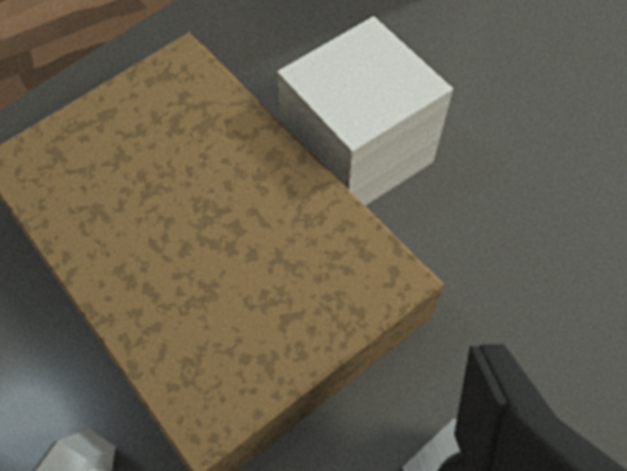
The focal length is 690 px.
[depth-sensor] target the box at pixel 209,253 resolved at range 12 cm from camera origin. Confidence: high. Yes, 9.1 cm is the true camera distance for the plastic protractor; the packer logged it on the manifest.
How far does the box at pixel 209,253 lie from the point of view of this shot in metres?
According to the information above, 0.12 m.
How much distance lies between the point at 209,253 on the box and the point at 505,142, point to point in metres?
I get 0.071 m.
